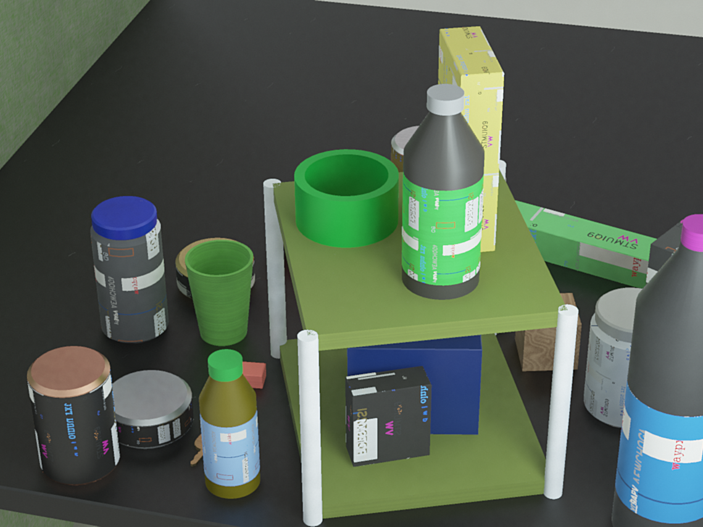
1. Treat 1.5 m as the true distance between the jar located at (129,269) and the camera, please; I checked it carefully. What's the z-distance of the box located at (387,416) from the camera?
1.35 m.
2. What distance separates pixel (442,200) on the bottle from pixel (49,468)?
0.43 m.
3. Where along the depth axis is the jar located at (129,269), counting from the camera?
1.5 m.
